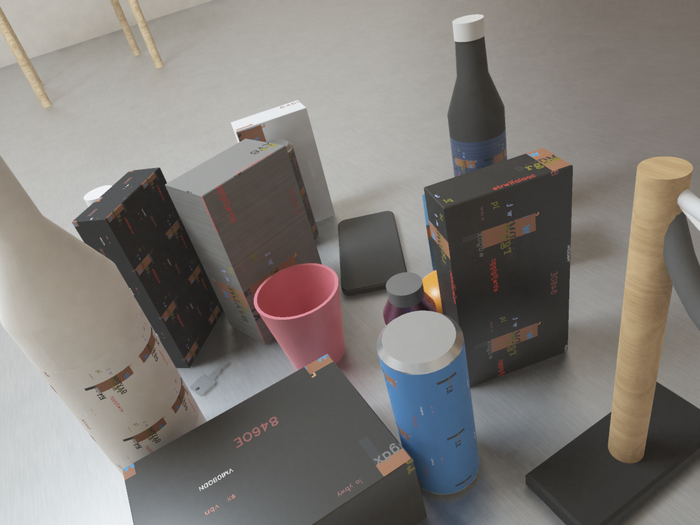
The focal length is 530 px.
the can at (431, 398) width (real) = 5 centimetres
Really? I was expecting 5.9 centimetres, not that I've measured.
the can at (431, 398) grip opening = 5 centimetres
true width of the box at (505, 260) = 10 centimetres
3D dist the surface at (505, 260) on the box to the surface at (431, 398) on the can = 12.5 centimetres
